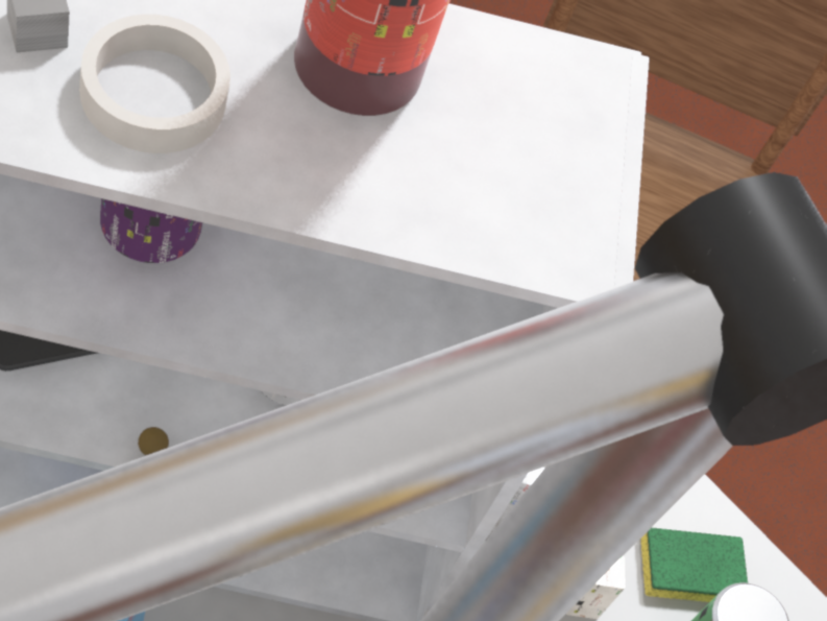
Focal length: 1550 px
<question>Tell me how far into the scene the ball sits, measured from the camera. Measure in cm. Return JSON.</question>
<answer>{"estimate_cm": 126.3}</answer>
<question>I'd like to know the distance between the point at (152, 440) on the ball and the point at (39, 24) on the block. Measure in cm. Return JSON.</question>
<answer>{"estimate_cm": 39.6}</answer>
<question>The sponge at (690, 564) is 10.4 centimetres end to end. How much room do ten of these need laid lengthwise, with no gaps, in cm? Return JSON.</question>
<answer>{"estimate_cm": 104}</answer>
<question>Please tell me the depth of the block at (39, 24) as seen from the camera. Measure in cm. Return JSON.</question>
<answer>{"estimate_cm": 98.4}</answer>
